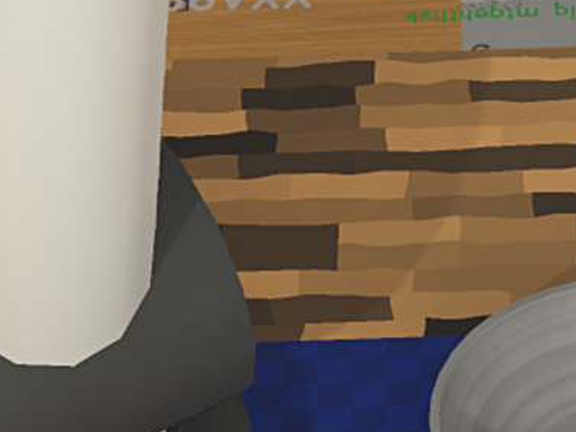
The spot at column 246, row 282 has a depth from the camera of 120.4 cm.
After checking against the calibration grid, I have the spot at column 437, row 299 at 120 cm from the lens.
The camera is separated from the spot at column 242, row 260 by 122.2 cm.
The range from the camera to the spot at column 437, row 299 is 120 cm.
